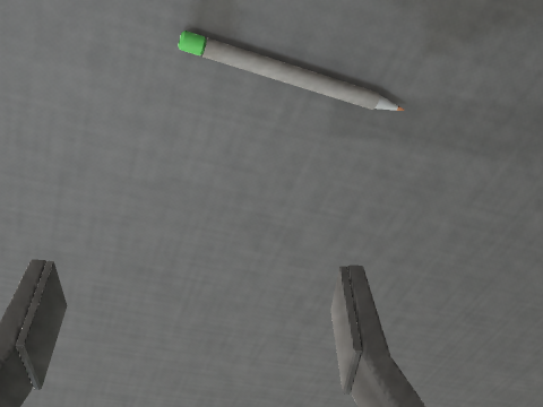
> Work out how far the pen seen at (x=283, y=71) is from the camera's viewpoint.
20.5 centimeters
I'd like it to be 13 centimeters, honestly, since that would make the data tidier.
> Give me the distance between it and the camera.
20.5 centimeters
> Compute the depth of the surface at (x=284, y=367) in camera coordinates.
35 centimeters
